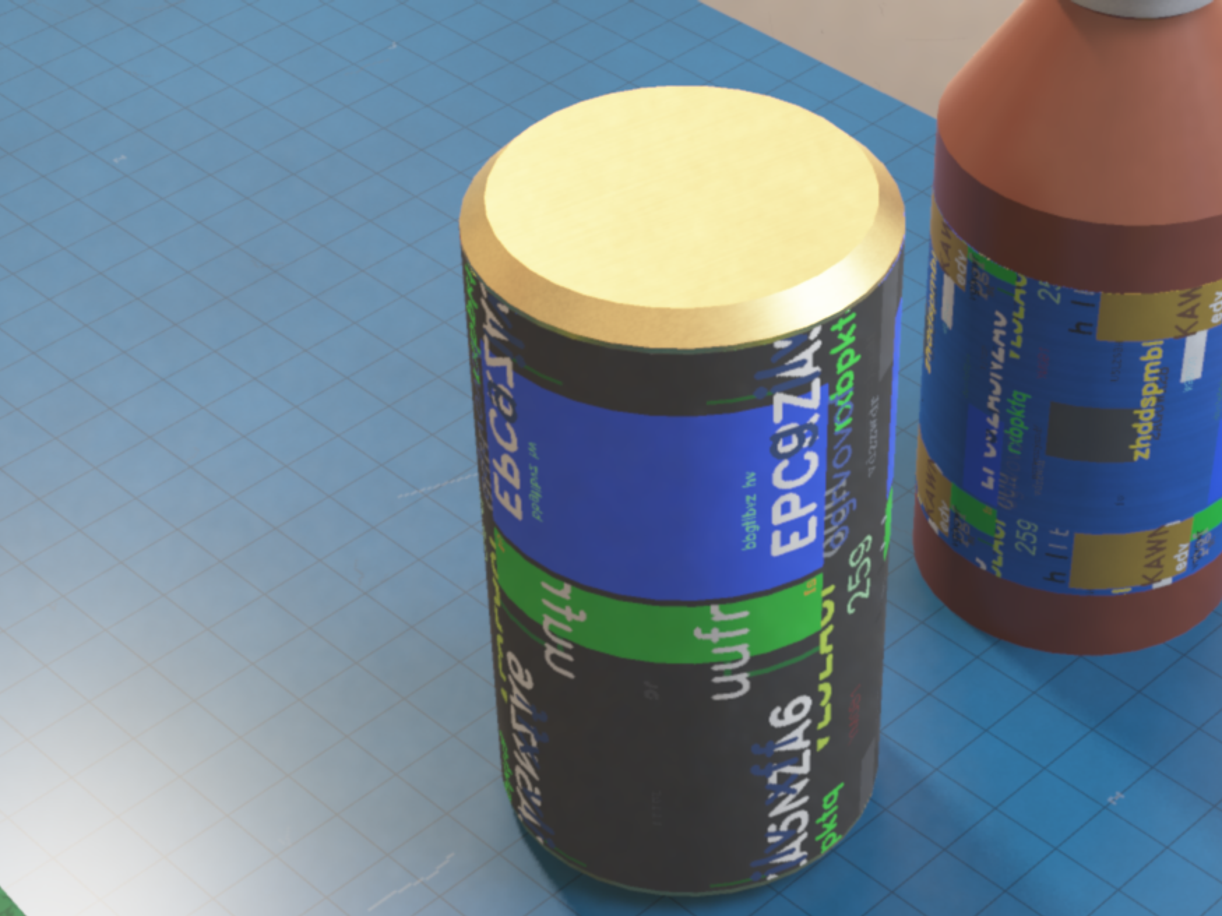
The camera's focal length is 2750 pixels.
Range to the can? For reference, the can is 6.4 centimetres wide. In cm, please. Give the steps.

True span ≈ 6.4 cm (from the question)
Opposite edges: (479, 491), (891, 491)
Apparent span = 891 - 479 = 412 px
Distance from the camera = focal length × true span / apparent span = 2750 × 6.4 / 412 = 42.7 cm
